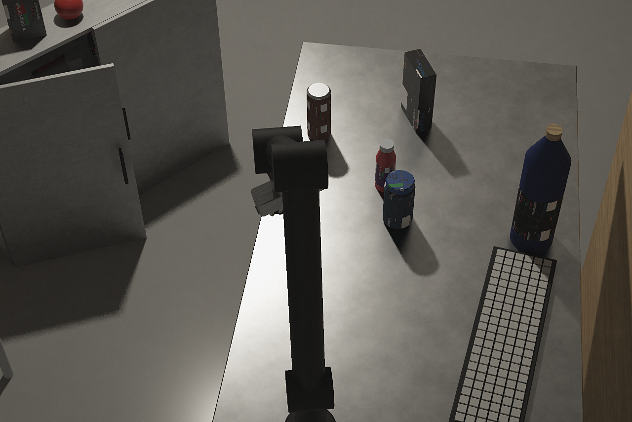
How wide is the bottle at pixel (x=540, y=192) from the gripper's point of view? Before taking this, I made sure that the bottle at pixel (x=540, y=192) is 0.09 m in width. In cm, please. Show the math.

Actual size = 9.0 cm (as stated)
No estimate is needed, so the answer is 9.0 cm.
